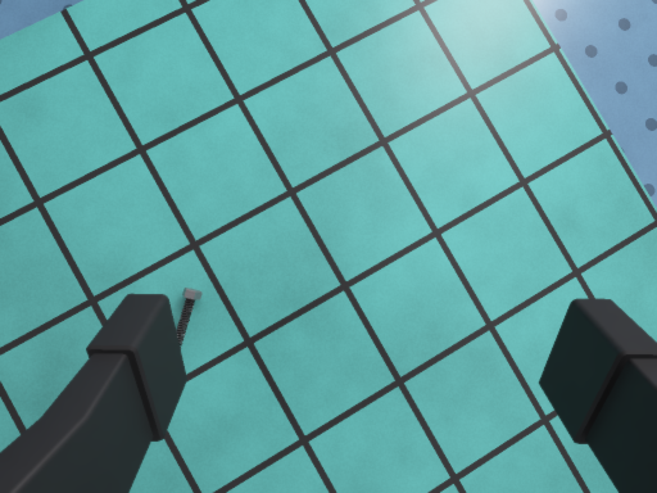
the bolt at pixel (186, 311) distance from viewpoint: 147 mm
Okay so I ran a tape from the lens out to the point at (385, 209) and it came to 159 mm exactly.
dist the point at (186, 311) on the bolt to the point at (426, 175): 111 mm
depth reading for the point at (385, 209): 159 mm
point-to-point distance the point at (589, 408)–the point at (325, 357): 95 mm
